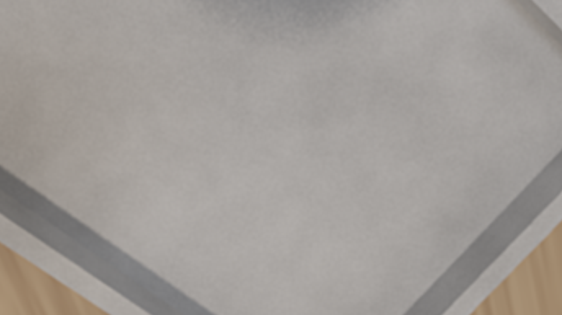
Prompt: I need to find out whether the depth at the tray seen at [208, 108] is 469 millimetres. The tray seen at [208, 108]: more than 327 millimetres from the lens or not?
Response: nope

